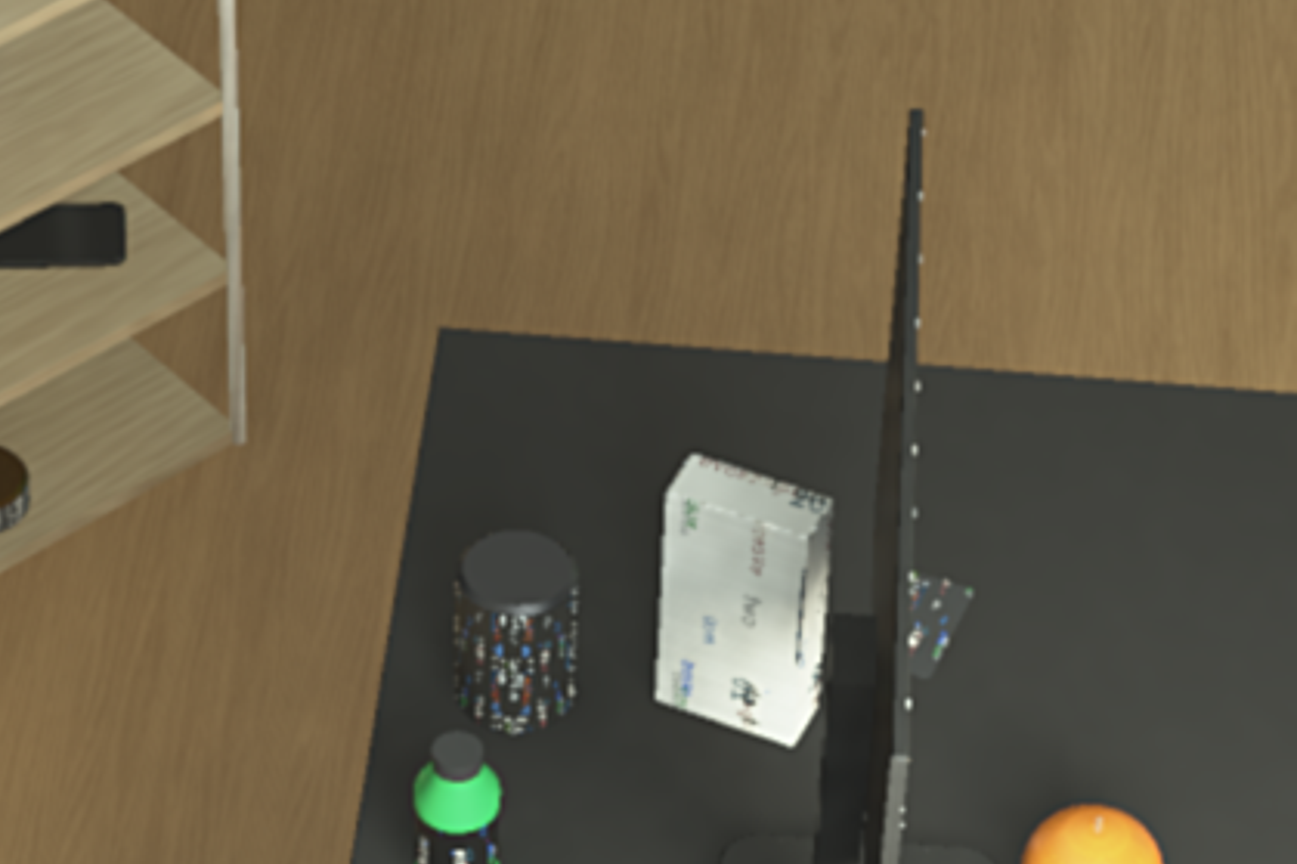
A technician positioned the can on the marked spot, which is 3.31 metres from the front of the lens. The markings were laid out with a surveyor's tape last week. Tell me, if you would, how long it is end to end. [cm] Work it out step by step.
Depth = 331.0 cm (as stated)
Endpoints: (516, 531), (516, 732)
Size in the image = 732 - 531 = 201 px
Focal length ≈ 5410 px
Physical size = depth × size in the image / focal length = 331.0 × 201 / 5410 = 12.3 cm
